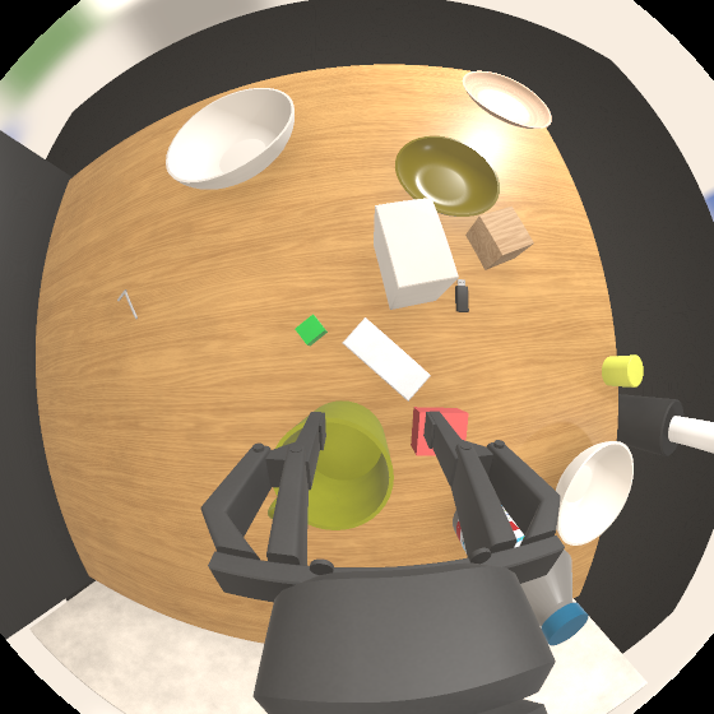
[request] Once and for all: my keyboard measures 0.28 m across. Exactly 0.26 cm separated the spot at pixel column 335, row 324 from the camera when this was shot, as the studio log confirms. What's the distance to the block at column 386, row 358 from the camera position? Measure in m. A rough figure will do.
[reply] Approx. 0.24 m.
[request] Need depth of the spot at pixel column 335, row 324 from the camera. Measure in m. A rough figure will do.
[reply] Roughly 0.26 m. The 0.26 cm figure must have the wrong number or unit.
